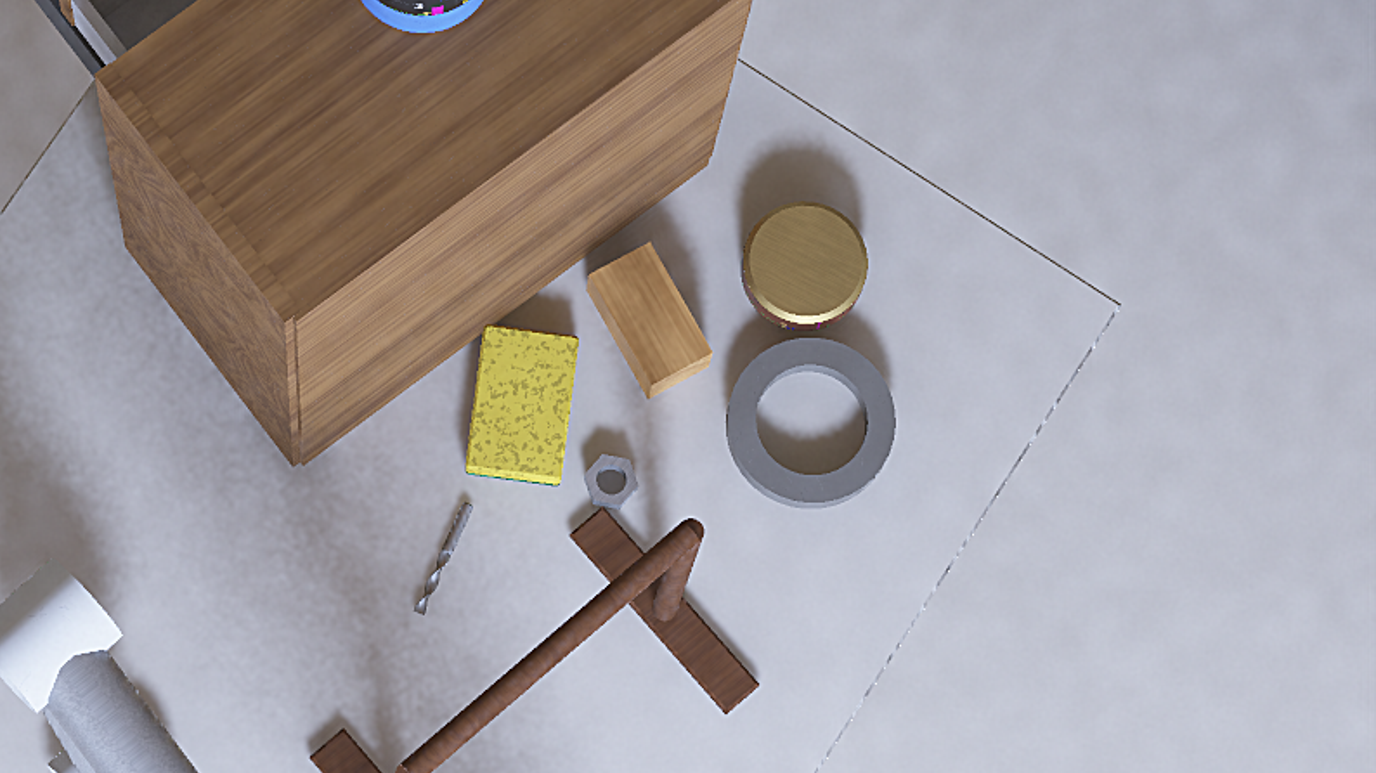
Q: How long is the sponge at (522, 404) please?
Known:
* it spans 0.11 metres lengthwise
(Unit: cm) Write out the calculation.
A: True span ≈ 11.0 cm (from the question)
So the length is 11.0 cm.
